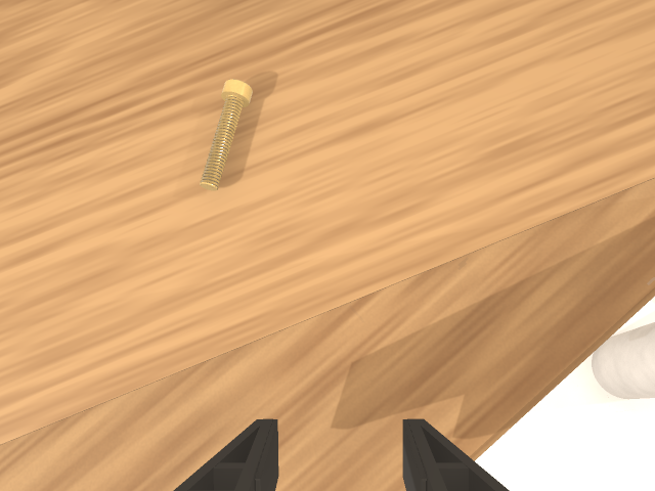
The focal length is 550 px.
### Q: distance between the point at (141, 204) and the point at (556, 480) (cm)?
~77.4 cm

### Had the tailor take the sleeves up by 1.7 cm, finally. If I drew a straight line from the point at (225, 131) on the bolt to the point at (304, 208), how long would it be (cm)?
Somewhere around 3.5 cm.

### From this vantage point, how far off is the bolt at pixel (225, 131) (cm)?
Around 17.3 cm.

